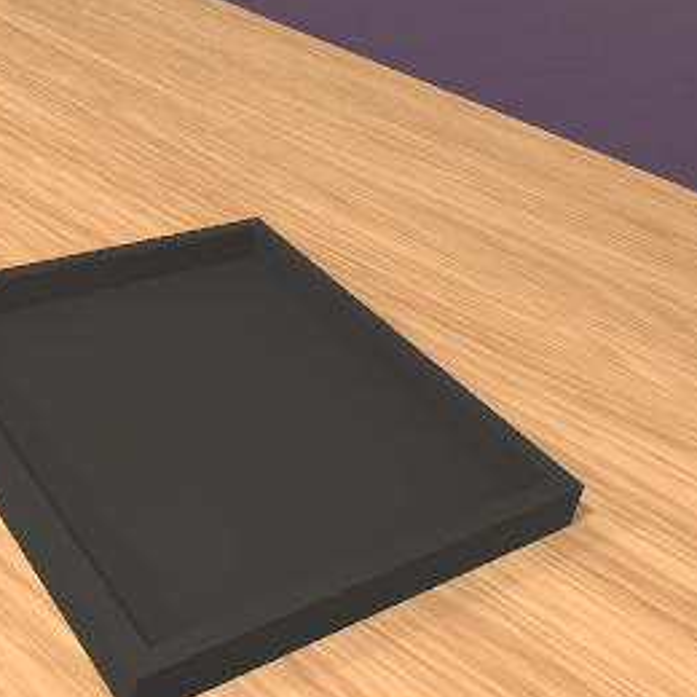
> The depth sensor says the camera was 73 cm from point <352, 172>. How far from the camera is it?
73 cm
